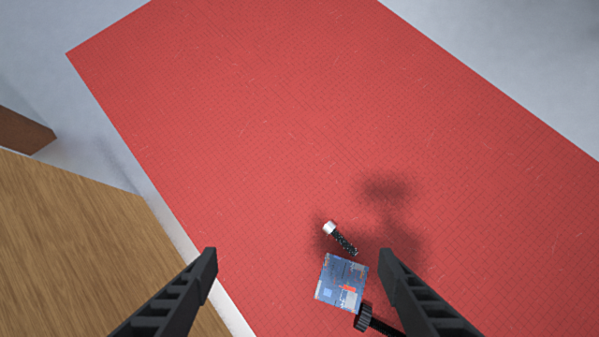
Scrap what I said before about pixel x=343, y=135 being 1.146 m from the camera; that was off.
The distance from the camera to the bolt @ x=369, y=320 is 0.387 m.
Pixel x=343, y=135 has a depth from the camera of 0.524 m.
